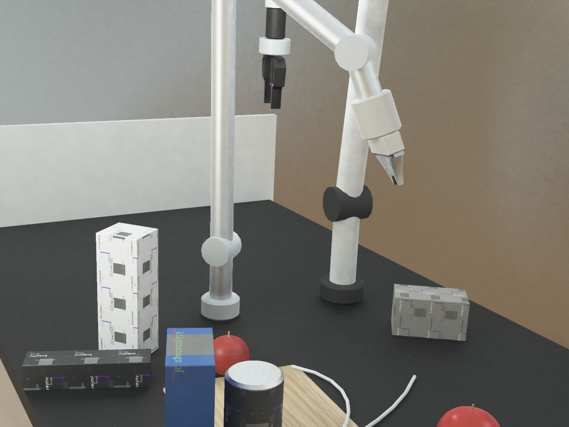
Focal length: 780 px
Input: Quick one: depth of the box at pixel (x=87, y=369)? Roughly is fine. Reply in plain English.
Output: About 113 centimetres from the camera.
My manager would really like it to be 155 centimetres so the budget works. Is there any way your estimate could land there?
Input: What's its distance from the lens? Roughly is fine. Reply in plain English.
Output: The box at pixel (x=87, y=369) sits about 113 centimetres away.
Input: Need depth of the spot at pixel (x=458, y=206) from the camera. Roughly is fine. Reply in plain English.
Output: Looks like 353 centimetres.
